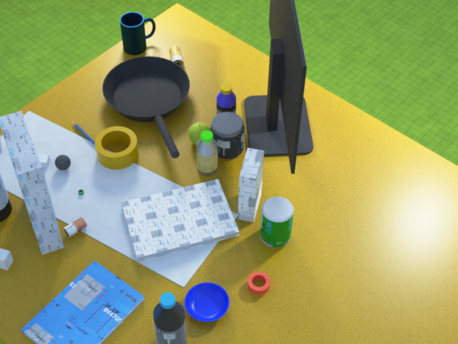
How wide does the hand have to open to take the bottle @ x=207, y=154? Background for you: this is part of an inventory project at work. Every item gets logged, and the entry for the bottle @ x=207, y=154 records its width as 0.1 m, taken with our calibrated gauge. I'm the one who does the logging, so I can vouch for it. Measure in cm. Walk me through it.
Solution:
Physical span = 10.0 cm (your figure)
Answer: 10.0 cm
